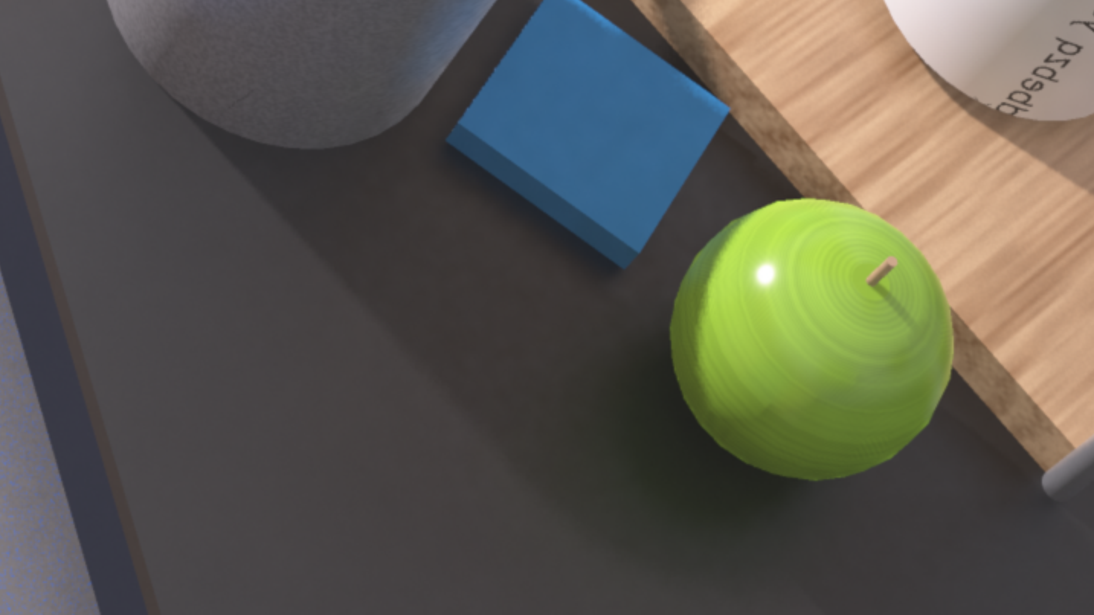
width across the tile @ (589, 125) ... 5 cm
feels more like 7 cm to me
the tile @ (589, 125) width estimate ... 5 cm
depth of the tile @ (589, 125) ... 85 cm
